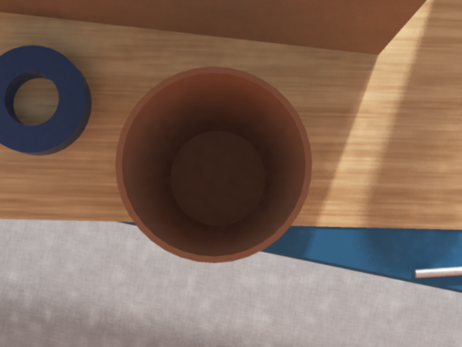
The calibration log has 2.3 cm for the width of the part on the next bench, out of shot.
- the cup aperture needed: 9 cm
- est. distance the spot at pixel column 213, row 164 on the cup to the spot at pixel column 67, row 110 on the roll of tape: 9 cm
